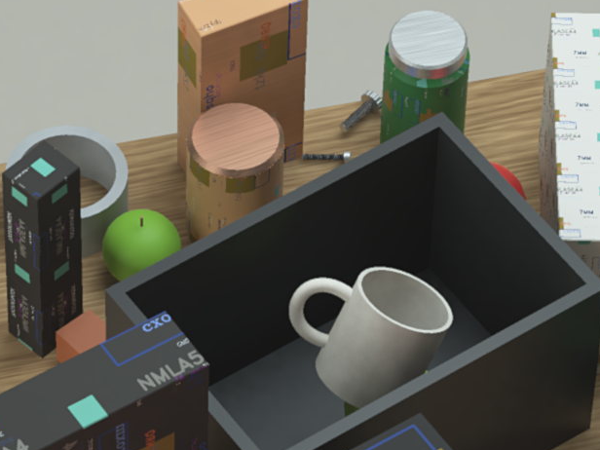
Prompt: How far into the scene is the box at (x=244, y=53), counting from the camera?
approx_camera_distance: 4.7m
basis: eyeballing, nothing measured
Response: 3.5m

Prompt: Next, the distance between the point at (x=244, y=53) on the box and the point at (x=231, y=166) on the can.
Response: 0.1m

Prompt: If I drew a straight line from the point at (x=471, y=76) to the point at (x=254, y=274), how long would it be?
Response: 1.2m

